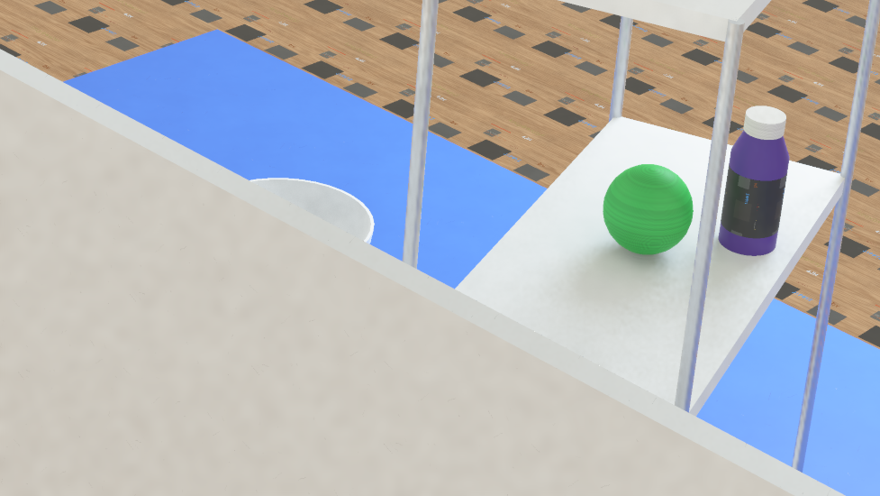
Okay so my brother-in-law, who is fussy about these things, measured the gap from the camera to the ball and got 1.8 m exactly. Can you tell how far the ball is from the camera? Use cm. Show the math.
Depth = 180.0 cm (your figure)
There's nothing to calculate: the depth is 180.0 cm.
